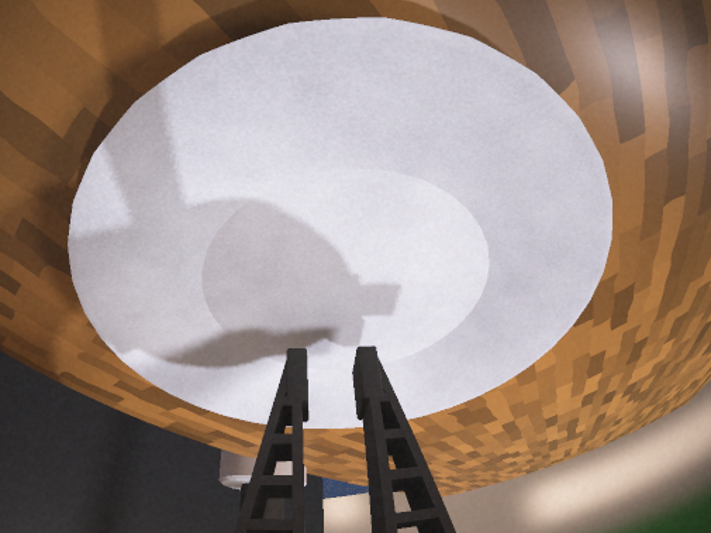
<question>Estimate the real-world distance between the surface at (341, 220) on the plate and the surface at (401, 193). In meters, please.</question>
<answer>0.018</answer>
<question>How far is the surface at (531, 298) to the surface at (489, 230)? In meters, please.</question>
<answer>0.036</answer>
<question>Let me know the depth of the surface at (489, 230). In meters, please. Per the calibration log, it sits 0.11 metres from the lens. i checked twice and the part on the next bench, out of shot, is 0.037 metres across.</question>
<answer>0.11</answer>
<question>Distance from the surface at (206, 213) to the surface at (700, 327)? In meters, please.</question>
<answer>0.38</answer>
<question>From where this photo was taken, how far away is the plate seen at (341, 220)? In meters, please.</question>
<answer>0.103</answer>
